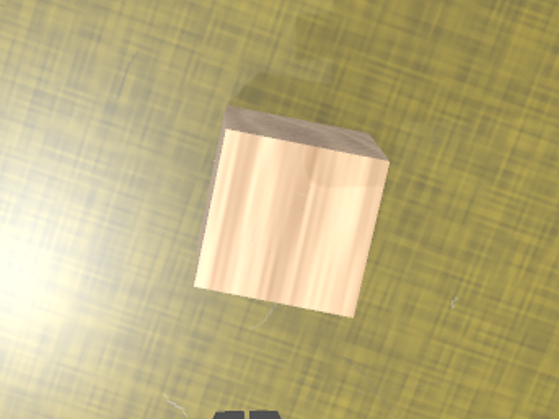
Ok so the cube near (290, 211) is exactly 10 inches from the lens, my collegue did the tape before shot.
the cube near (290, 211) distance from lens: 10 inches.
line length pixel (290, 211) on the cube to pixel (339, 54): 2 inches.
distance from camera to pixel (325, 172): 10 inches.
